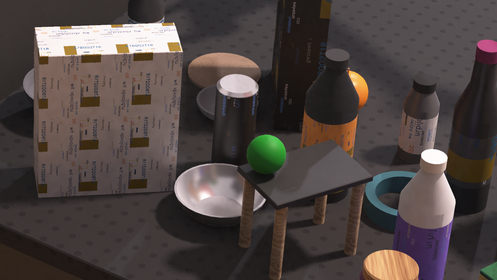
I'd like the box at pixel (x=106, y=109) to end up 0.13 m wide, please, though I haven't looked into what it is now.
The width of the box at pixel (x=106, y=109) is 0.18 m.
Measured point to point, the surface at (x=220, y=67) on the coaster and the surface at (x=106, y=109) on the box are 0.37 m apart.
